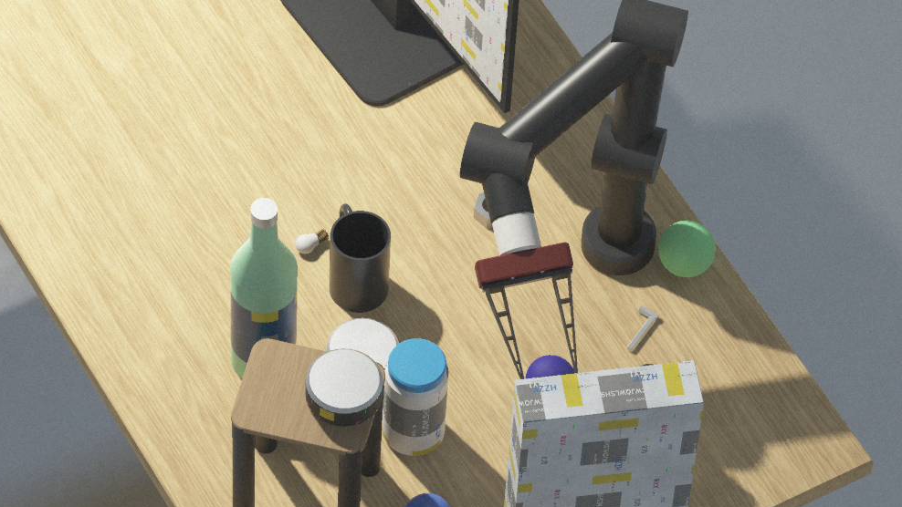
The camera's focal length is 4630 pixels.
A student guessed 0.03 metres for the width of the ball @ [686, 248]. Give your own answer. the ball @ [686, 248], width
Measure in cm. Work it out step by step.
Depth ≈ 539.7 cm
Endpoints: (658, 248), (715, 248)
Span in the image = 715 - 658 = 57 px
Actual span = depth * span in the image / focal length = 539.7 * 57 / 4630 = 6.6 cm
